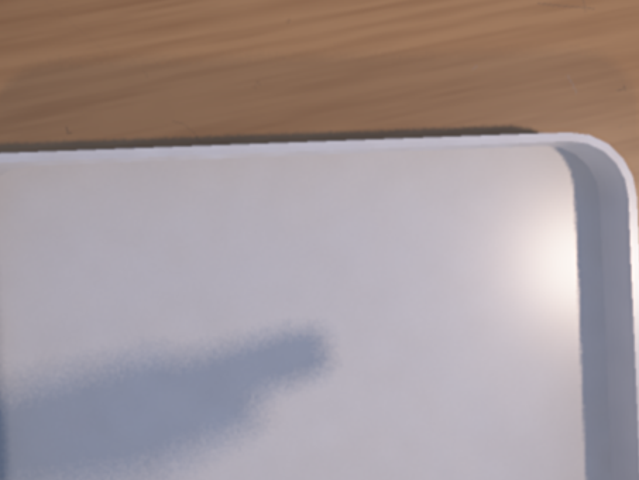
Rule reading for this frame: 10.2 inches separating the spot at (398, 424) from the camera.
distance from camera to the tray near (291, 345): 10.1 inches
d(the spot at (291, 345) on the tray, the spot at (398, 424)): 1.6 inches
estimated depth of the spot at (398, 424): 10.2 inches
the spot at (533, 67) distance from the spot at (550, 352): 3.6 inches
